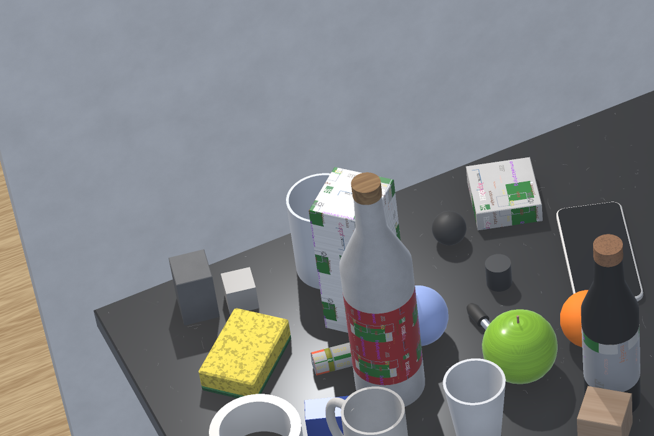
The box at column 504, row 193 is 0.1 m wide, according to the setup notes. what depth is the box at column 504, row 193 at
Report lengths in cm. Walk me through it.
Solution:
Physical size = 10.0 cm (as stated)
Edges: (470, 198), (537, 188)
Apparent size = √((537 − 470)² + (198 − 188)²) = 68 px
Focal length ≈ 2470 px
Depth = focal length × physical size ÷ apparent size = 2470 × 10.0 ÷ 68 = 363.2 cm
